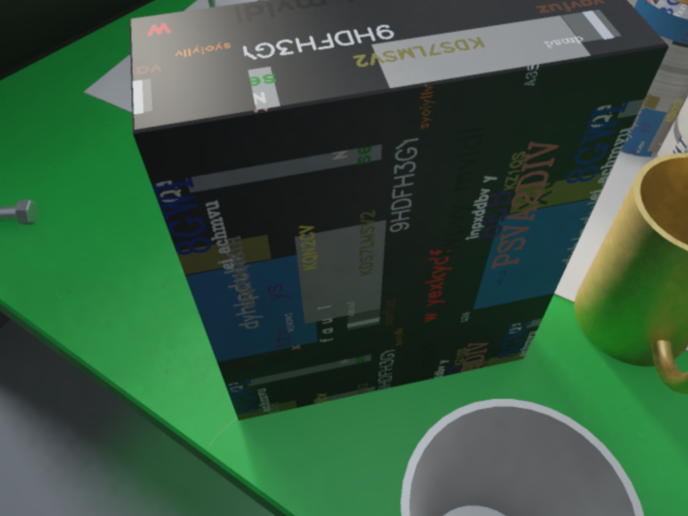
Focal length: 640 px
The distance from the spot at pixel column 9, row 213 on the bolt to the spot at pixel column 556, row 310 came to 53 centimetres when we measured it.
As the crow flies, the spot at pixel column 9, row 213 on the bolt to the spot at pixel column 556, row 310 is 53 centimetres.
